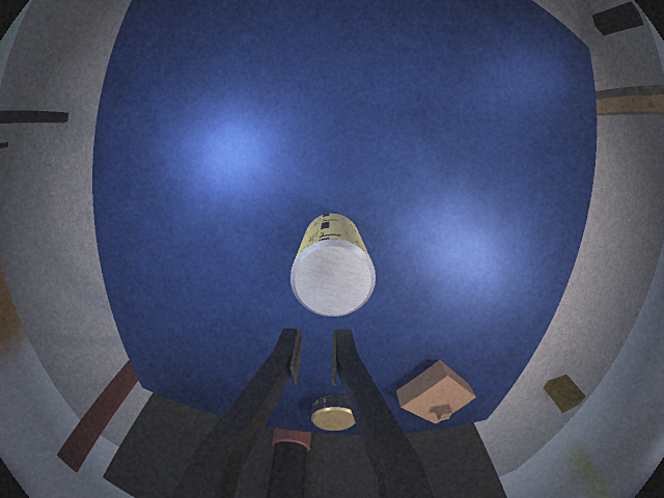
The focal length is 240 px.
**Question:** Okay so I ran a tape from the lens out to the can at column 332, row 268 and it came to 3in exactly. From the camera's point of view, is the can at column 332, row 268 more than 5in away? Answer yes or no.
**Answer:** No.

